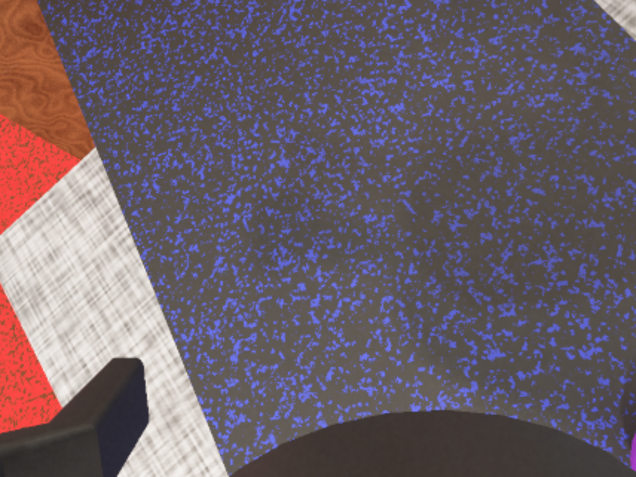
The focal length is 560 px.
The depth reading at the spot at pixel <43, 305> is 28.4 centimeters.
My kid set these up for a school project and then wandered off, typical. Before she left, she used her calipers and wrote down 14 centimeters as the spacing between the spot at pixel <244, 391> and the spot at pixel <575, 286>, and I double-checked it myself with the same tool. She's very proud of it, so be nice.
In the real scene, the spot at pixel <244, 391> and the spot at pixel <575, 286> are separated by 14 centimeters, point to point.
